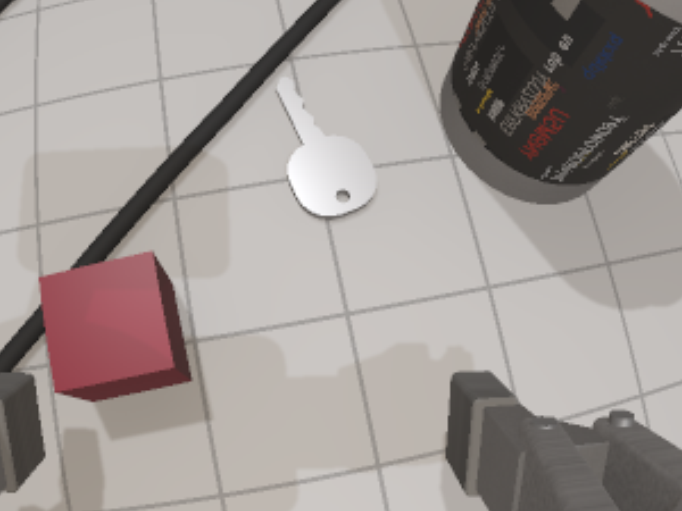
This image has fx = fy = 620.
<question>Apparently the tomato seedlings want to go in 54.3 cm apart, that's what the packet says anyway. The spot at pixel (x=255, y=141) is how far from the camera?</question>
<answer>The spot at pixel (x=255, y=141) sits about 17.8 cm away.</answer>
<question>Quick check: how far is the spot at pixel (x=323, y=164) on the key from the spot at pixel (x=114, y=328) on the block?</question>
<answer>Approximately 7.7 cm.</answer>
